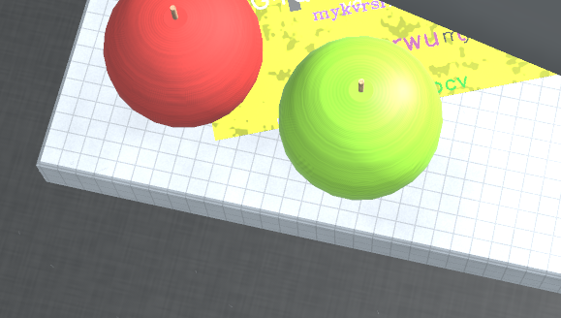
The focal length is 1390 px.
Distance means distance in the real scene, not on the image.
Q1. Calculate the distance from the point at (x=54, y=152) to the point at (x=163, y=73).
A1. 0.088m.

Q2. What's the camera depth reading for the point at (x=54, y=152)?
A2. 0.68m.

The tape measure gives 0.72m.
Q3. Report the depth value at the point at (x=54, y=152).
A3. 0.72m.

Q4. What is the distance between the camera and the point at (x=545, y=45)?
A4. 0.698m.

